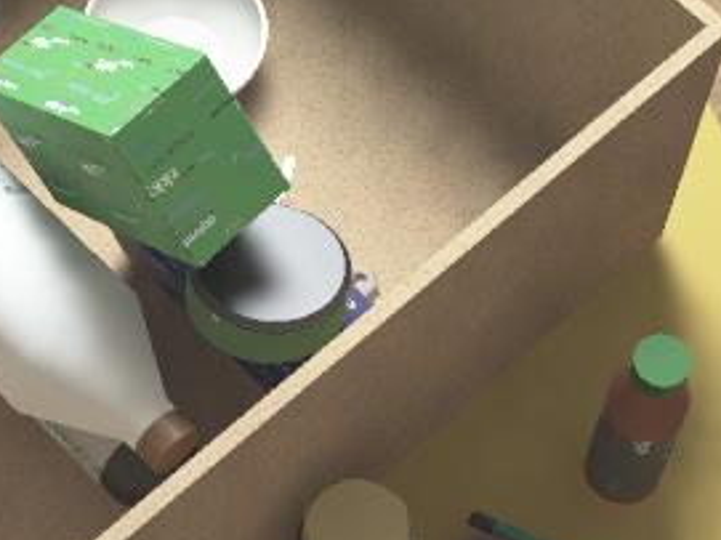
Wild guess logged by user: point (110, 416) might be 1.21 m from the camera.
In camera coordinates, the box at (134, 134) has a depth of 1.32 m.
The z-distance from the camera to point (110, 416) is 1.39 m.
